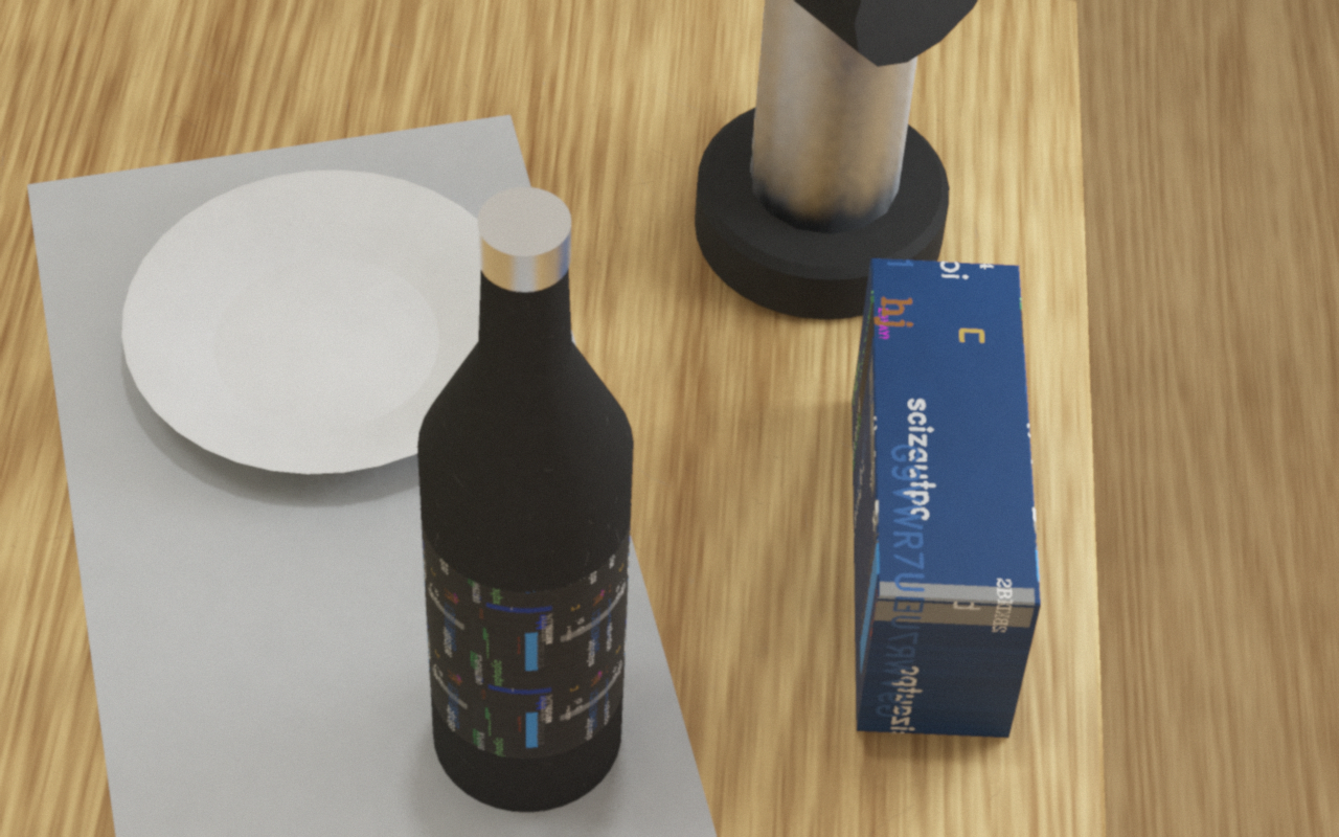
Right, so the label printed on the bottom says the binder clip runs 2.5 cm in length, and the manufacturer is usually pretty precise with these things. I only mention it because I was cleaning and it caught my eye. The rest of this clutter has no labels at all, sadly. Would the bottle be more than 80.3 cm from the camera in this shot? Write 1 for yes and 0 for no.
1
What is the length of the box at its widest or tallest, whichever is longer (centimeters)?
19.6 cm
